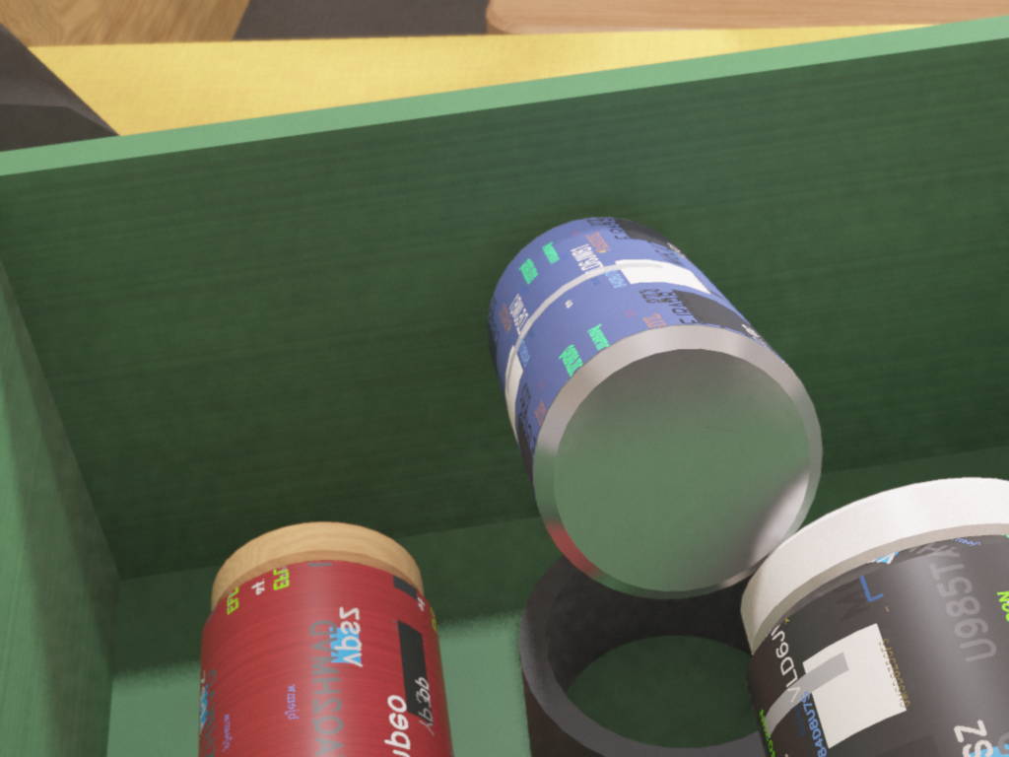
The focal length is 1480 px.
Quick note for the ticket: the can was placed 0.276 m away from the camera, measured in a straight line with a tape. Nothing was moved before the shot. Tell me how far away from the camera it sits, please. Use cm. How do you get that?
Depth ≈ 27.6 cm (given)
So the depth is 27.6 cm.
